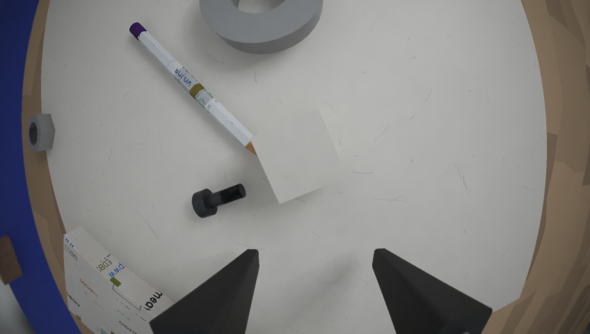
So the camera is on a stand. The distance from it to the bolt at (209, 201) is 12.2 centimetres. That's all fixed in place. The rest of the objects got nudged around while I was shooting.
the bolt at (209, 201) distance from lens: 12.2 centimetres
